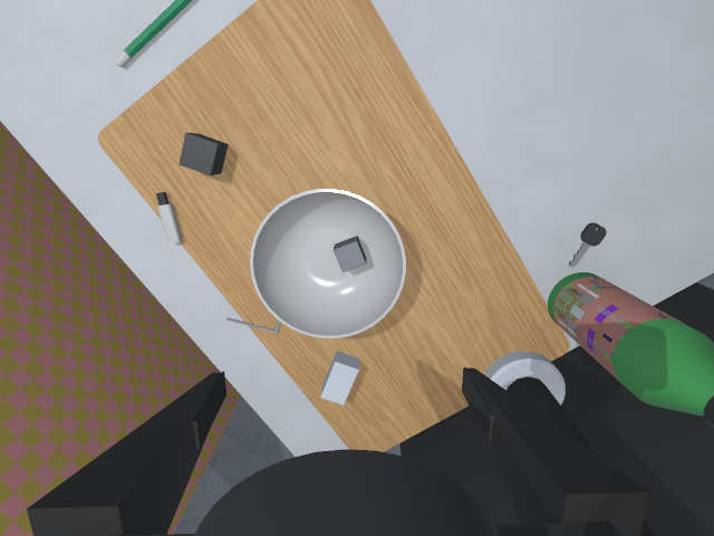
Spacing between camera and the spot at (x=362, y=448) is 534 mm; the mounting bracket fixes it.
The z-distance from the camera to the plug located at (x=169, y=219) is 435 mm.
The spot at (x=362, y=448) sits 534 mm from the camera.
